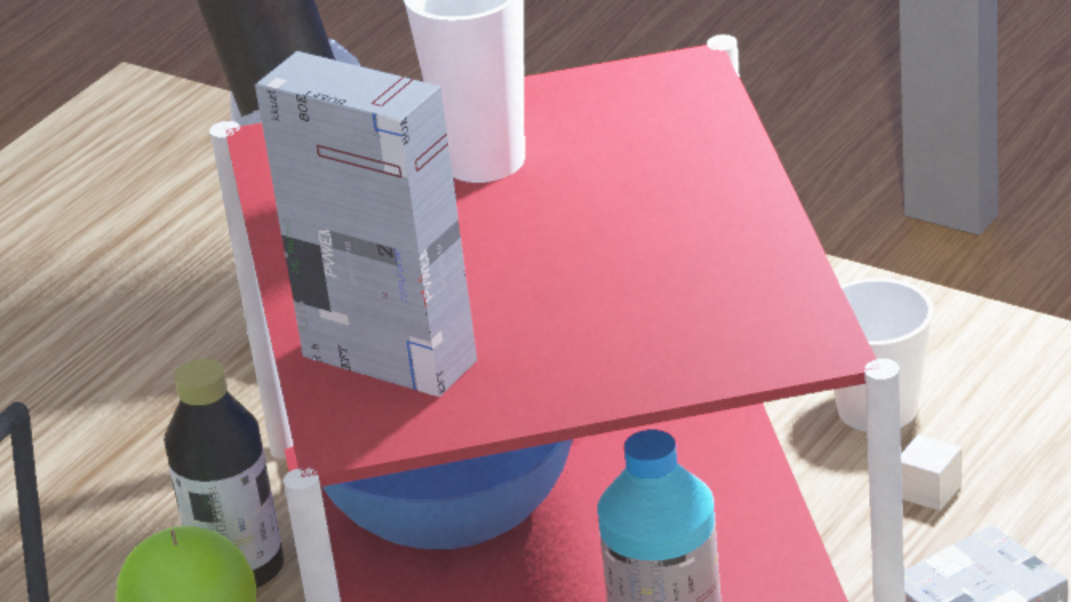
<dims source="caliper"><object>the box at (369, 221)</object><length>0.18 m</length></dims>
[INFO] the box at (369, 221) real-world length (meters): 0.18
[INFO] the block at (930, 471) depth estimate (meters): 1.96
